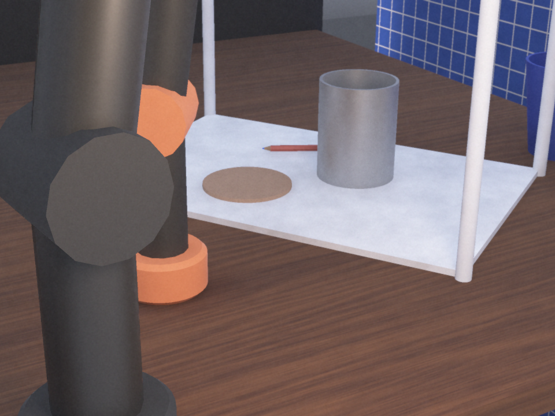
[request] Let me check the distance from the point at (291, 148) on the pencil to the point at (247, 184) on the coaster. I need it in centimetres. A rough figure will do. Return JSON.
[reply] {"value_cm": 12}
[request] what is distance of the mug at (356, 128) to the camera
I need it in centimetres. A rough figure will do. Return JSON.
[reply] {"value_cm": 92}
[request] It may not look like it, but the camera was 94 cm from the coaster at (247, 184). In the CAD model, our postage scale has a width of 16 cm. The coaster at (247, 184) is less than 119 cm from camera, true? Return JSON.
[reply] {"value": true}
